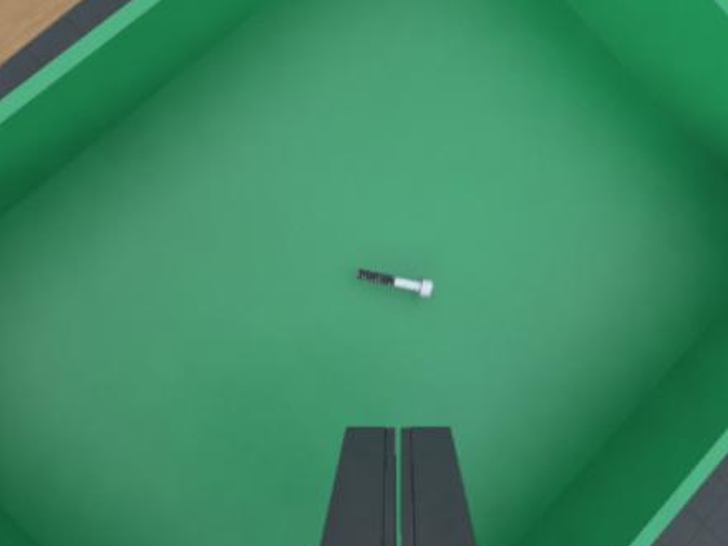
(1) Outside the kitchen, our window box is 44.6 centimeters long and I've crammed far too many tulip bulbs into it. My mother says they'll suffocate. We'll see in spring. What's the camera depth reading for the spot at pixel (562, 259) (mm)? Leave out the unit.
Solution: 282
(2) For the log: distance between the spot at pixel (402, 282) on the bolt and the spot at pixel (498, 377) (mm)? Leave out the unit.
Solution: 49
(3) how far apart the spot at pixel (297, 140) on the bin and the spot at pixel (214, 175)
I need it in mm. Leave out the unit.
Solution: 31
